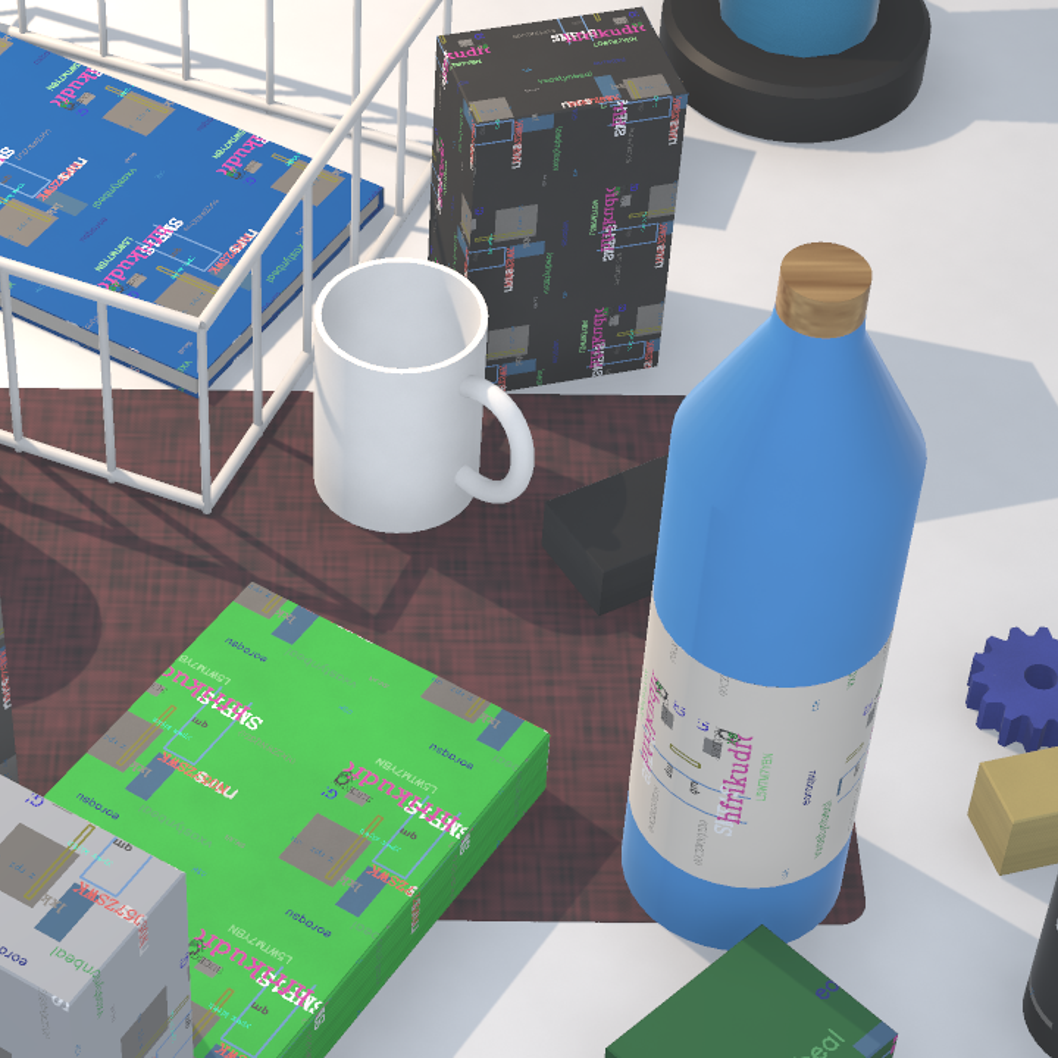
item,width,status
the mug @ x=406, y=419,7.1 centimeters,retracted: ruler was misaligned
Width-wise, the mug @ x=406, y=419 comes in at 8.1 centimeters.
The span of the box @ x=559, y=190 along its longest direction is 17.1 centimeters.
